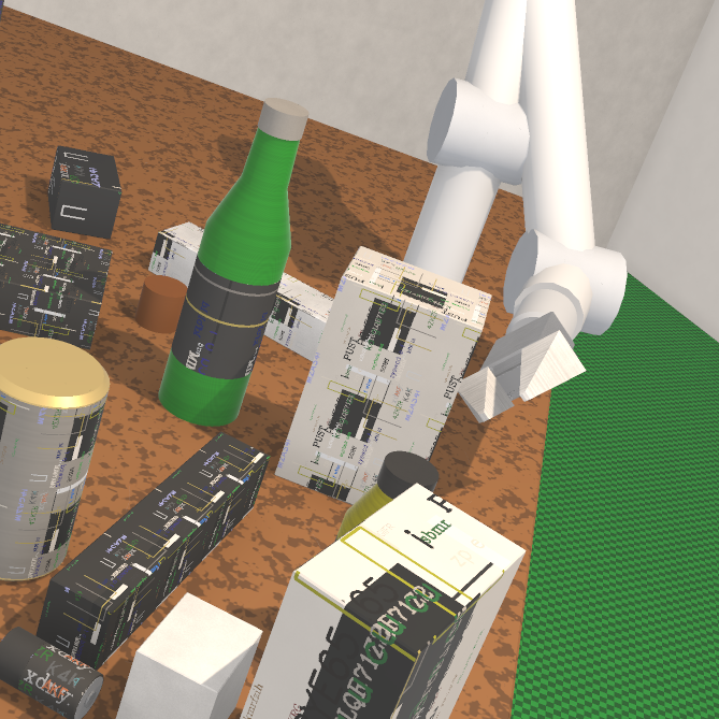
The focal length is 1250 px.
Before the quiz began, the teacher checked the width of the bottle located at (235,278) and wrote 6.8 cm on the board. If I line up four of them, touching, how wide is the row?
27.2 cm
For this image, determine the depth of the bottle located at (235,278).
96.5 cm
